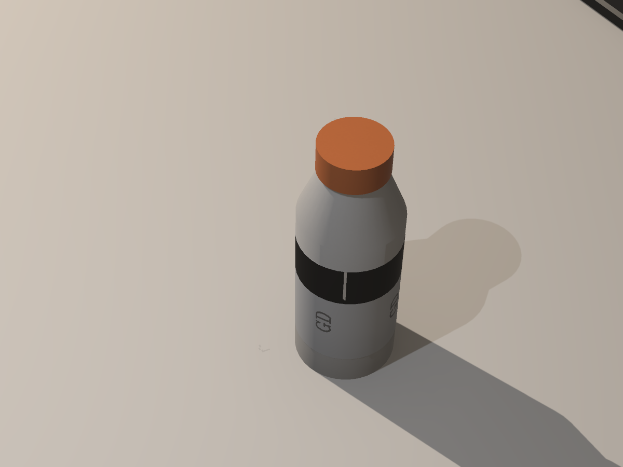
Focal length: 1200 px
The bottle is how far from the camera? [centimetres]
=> 46.8 centimetres.
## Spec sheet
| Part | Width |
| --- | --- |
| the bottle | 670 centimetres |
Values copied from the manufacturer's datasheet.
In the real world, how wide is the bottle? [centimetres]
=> Roughly 4.4 centimetres. The 670 centimetres figure must have the wrong number or unit.
